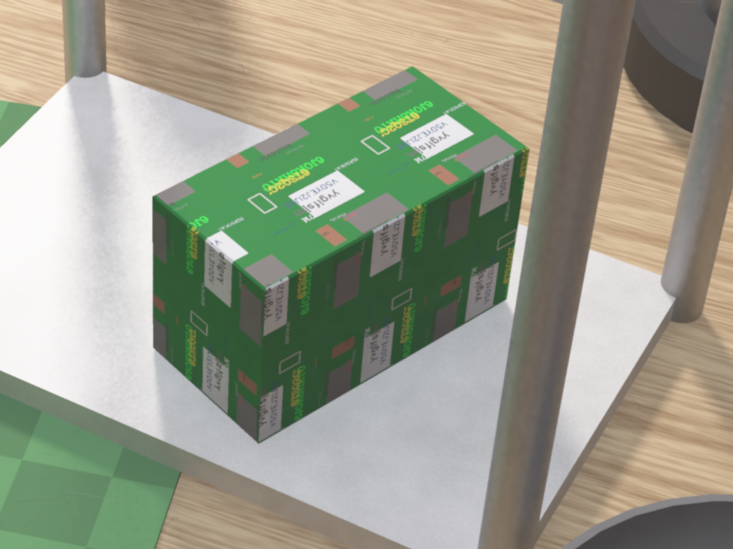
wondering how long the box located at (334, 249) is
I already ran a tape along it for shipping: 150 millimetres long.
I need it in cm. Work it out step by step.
Physical span = 15.0 cm, as given
Answer: 15.0 cm
